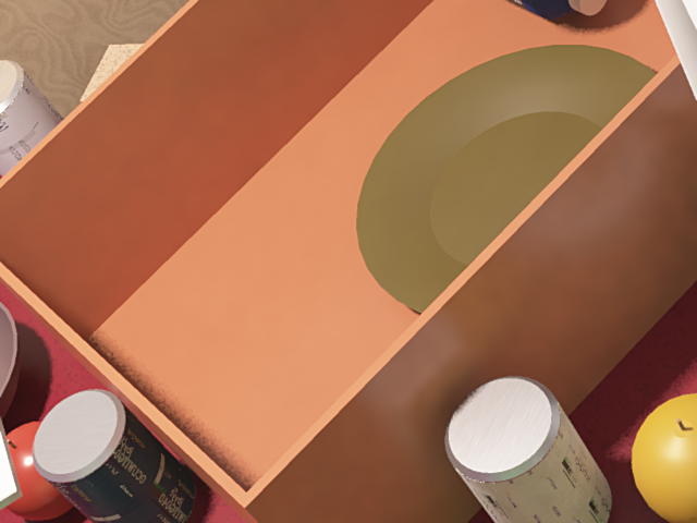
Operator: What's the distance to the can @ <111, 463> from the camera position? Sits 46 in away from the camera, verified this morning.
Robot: 46 in
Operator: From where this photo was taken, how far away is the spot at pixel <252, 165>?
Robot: 55.9 in
